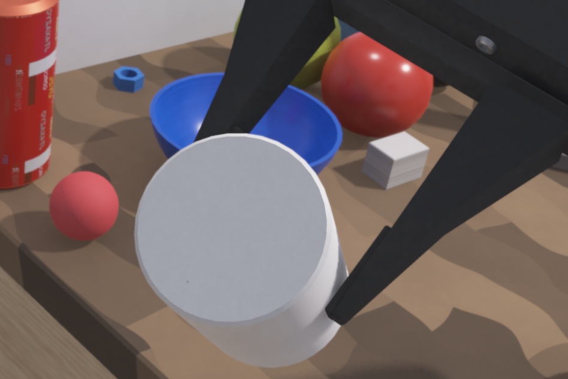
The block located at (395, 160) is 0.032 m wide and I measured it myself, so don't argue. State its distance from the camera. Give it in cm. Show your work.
Real span ≈ 3.2 cm (as stated)
Edge pixels: (388, 136), (402, 183)
Apparent span = √((402 − 388)² + (183 − 136)²) = 49 px
Focal length ≈ 1090 px
Depth = focal length × real span ÷ apparent span = 1090 × 3.2 ÷ 49 = 71.2 cm
